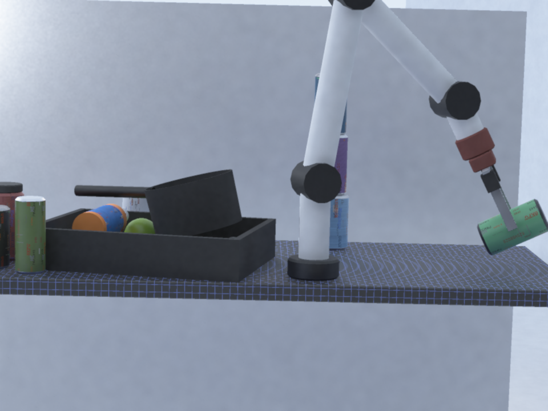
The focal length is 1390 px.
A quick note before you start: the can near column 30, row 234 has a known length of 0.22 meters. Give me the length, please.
0.22 meters.
